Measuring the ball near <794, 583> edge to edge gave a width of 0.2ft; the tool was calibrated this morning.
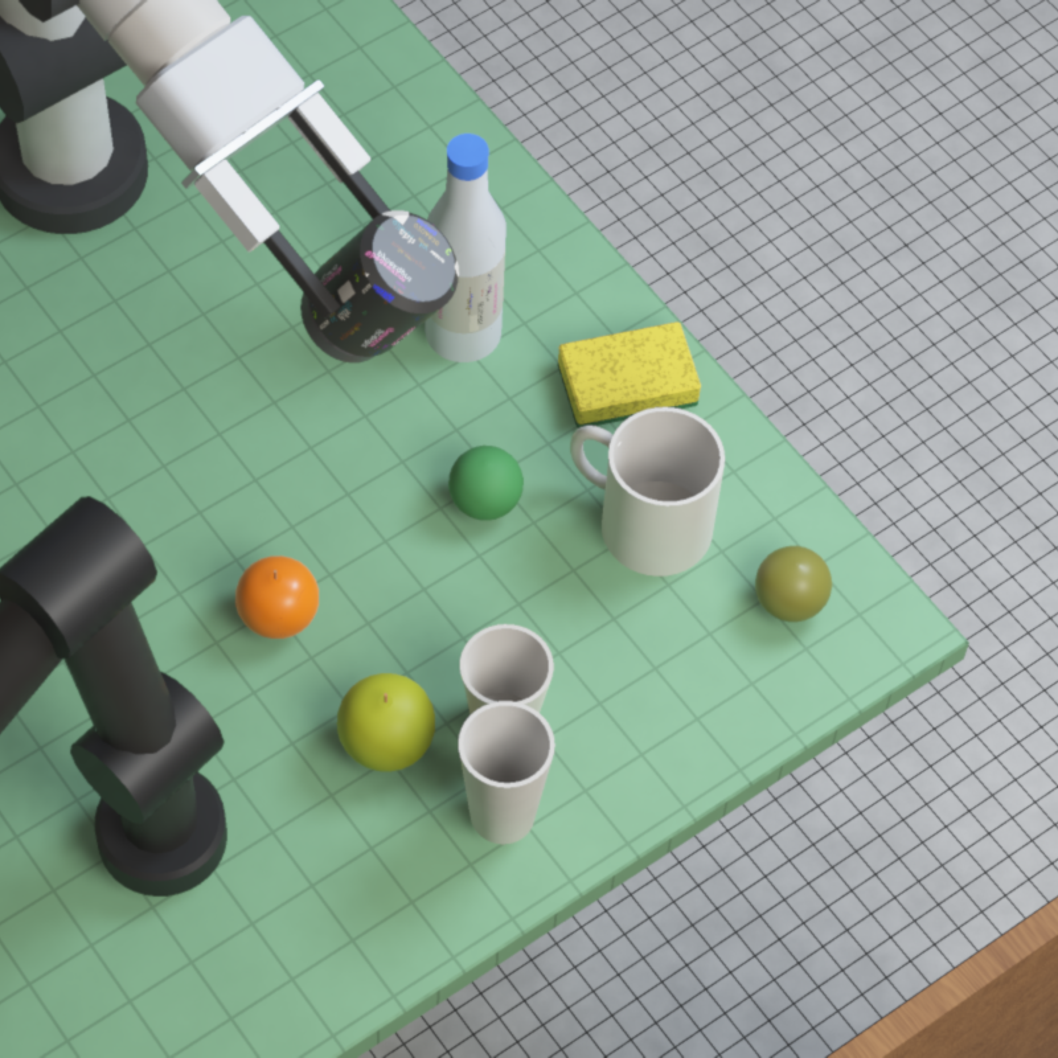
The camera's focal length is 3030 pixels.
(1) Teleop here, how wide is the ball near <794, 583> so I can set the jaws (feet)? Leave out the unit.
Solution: 0.2
